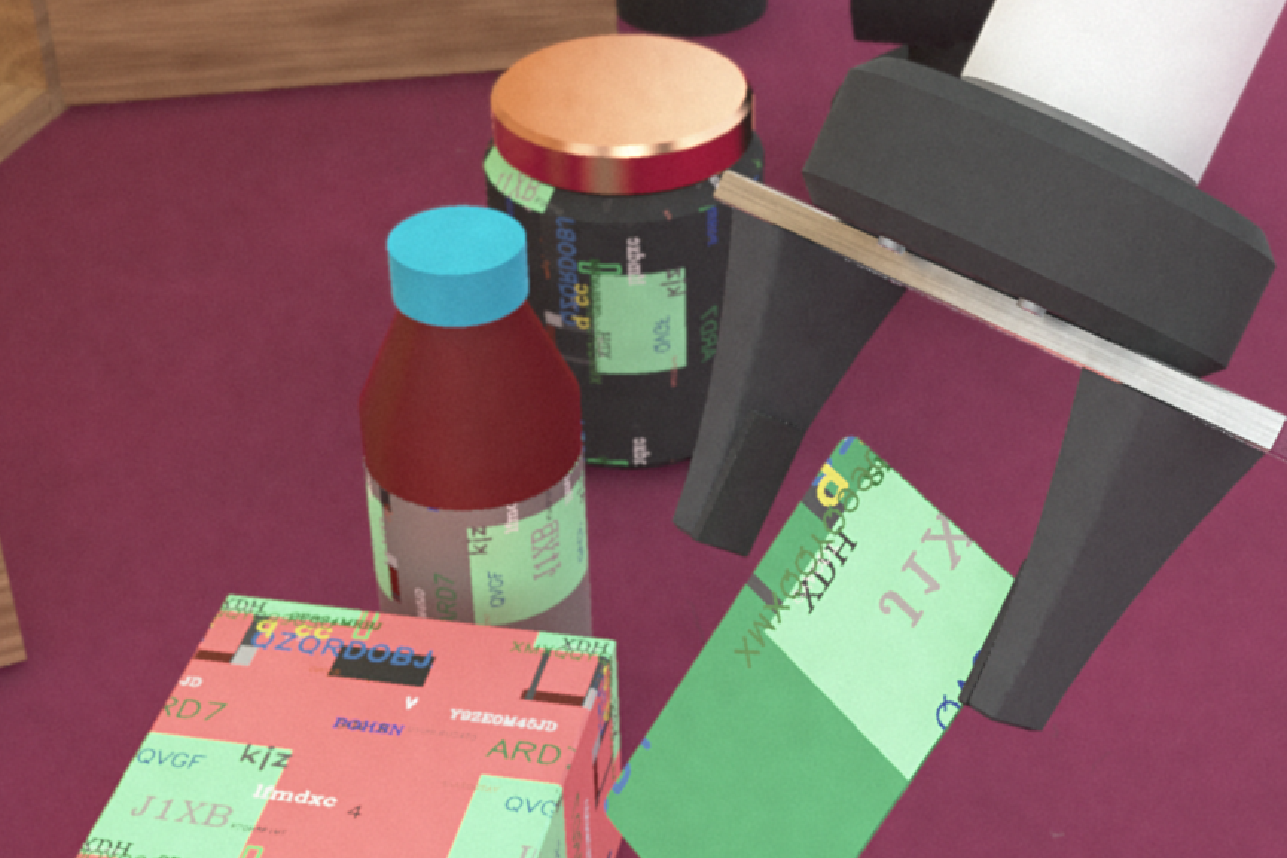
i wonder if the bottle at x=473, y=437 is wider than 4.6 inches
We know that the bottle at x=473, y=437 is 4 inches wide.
Nope

